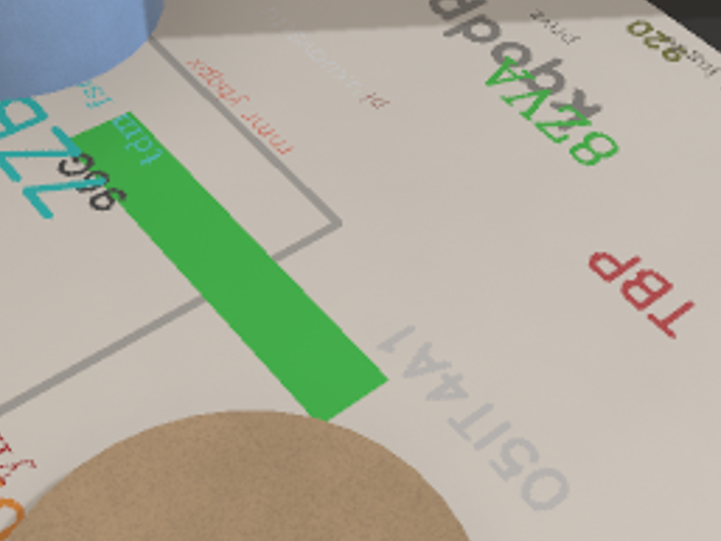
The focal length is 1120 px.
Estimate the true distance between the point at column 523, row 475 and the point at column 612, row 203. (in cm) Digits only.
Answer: 8.3
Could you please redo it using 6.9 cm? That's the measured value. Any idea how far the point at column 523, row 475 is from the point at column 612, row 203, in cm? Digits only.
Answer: 6.9
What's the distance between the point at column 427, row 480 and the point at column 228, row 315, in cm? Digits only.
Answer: 4.9
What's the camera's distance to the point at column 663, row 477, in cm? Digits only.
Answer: 19
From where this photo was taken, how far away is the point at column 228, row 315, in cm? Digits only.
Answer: 20.8
